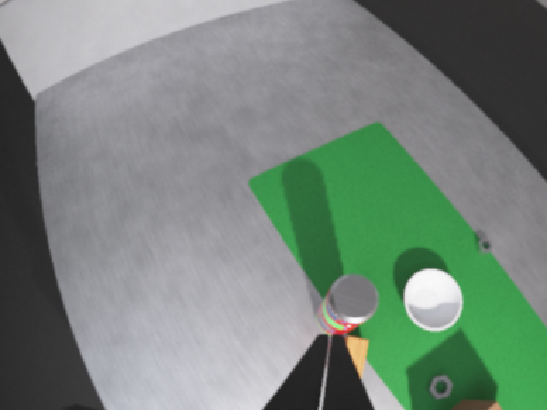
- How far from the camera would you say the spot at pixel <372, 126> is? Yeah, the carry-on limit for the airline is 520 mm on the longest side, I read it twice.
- 612 mm
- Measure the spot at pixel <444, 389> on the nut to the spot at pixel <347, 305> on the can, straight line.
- 231 mm
